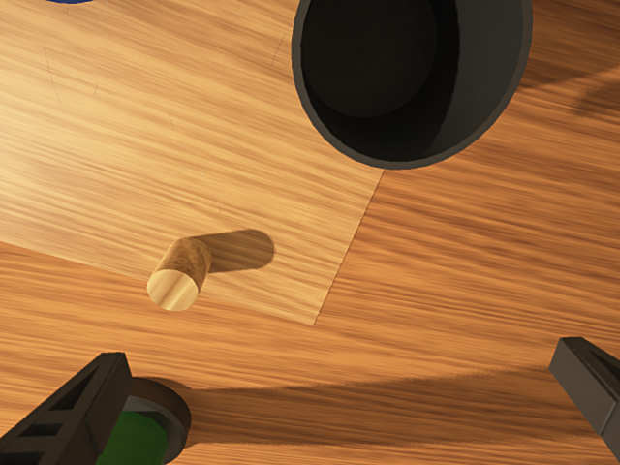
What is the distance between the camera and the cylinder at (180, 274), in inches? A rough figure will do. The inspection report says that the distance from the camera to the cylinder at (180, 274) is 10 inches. 10
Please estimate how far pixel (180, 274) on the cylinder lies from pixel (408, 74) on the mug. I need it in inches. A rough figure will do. 8
